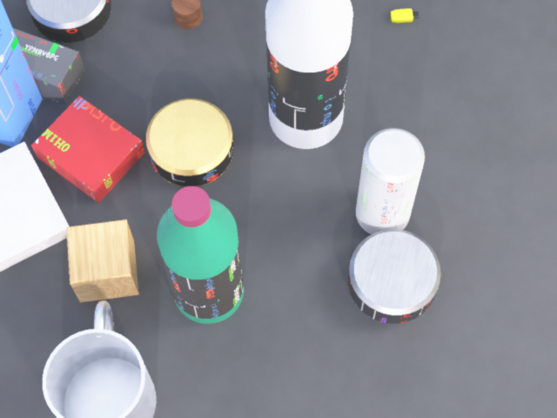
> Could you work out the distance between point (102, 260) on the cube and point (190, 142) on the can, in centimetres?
It's about 15.2 cm.
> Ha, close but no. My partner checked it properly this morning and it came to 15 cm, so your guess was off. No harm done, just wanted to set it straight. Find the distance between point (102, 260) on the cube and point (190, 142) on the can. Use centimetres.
According to the information above, 15 cm.
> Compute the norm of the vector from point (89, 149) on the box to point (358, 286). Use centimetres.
I get 29.3 cm.
